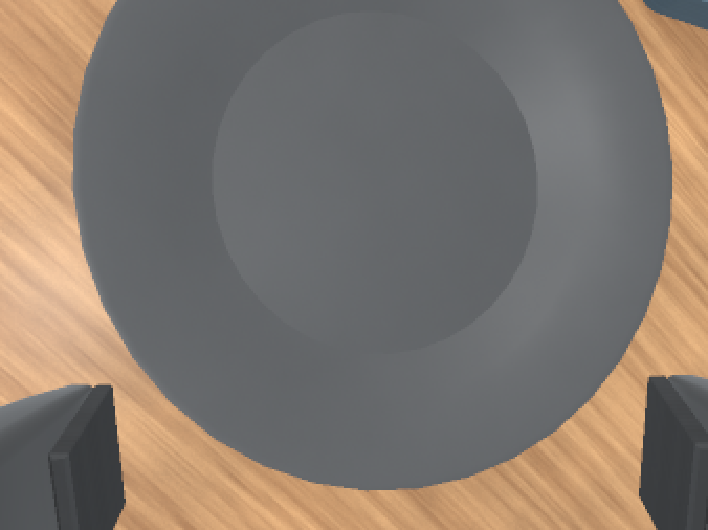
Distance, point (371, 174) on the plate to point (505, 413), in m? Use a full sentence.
From point (371, 174) on the plate to point (505, 413) it is 0.097 m.
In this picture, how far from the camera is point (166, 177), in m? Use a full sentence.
Seen from the camera, point (166, 177) lies at a depth of 0.326 m.
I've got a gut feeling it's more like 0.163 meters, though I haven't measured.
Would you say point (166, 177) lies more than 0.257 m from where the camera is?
Yep.
